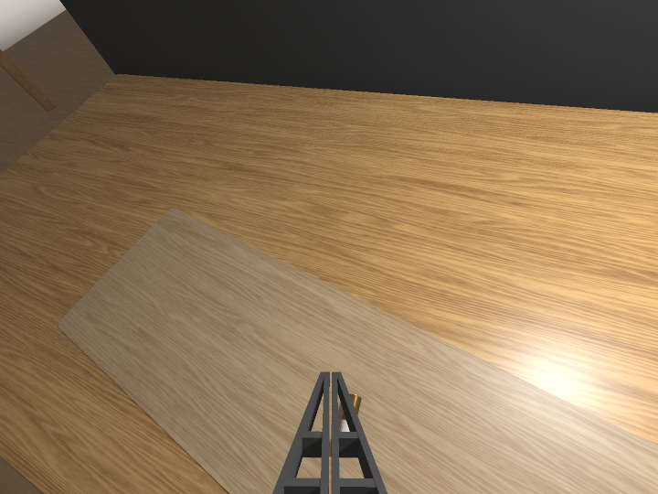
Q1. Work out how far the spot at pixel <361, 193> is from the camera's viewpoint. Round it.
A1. approximately 48 centimeters

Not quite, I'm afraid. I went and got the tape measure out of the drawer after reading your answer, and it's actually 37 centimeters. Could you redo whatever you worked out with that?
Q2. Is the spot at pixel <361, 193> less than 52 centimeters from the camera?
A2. yes

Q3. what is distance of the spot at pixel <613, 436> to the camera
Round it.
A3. approximately 21 centimeters

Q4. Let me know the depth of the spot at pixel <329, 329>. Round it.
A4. approximately 29 centimeters

